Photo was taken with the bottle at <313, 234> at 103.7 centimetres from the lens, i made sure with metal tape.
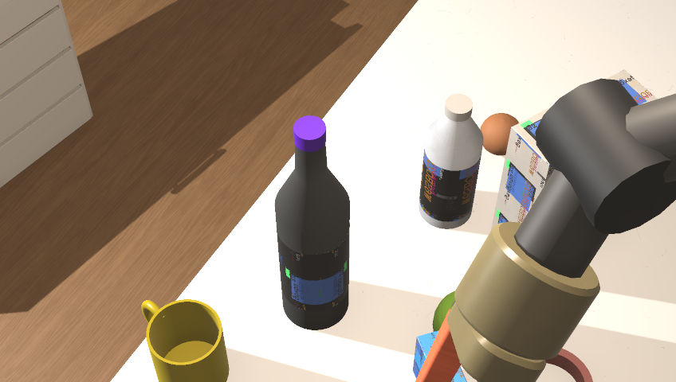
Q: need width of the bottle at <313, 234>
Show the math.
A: Distance ≈ 103.7 cm (your figure)
Endpoints: (276, 222), (349, 222)
Apparent span = 349 − 276 = 73 px
Focal length ≈ 1030 px
Real span = distance × apparent span ÷ focal length = 103.7 × 73 ÷ 1030 = 7.3 cm
